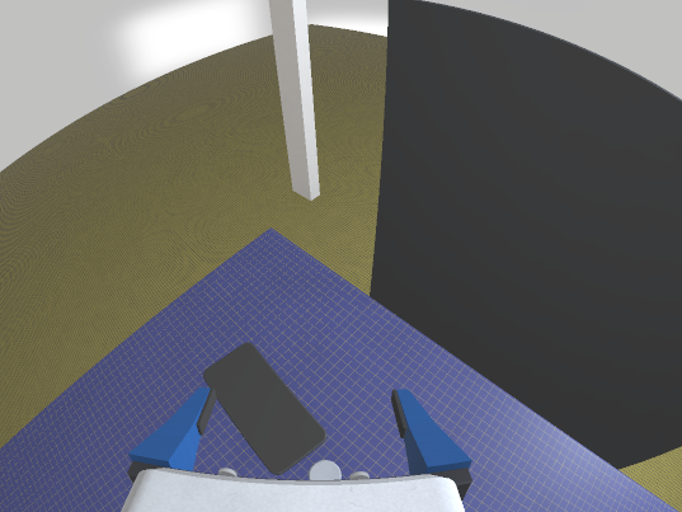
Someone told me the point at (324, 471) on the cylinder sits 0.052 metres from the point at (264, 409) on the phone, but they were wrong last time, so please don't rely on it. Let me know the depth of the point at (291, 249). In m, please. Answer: 0.513 metres
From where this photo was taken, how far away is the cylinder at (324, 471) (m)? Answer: 0.297 metres
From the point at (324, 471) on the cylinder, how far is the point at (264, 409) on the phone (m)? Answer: 0.097 metres
